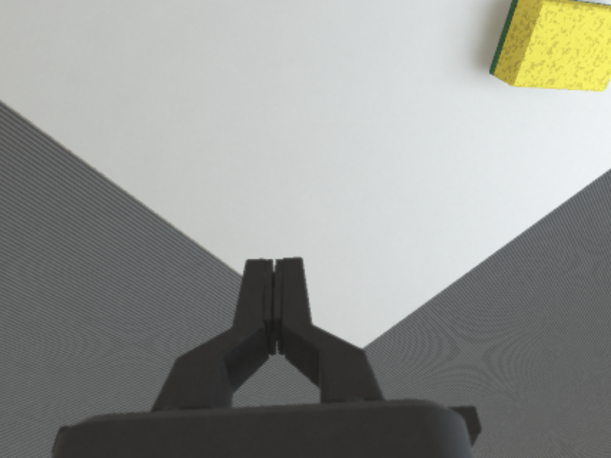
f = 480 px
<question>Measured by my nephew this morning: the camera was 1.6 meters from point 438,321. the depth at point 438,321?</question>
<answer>1.6 meters</answer>
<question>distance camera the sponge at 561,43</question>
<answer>Approximately 0.319 meters</answer>
